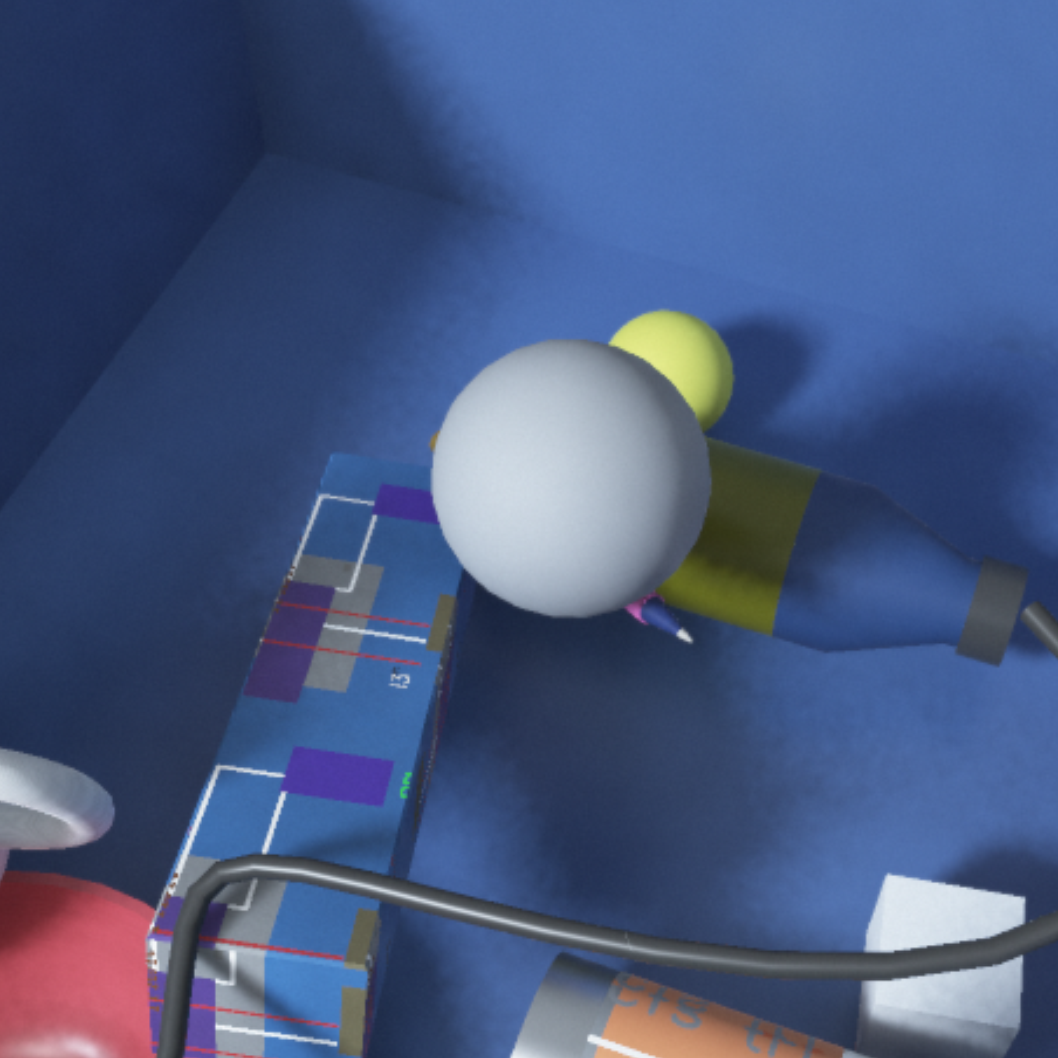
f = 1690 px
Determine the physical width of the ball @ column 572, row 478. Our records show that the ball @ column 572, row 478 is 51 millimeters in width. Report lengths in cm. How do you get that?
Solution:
True size = 5.1 cm (given)
There's nothing to calculate: the width is 5.1 cm.
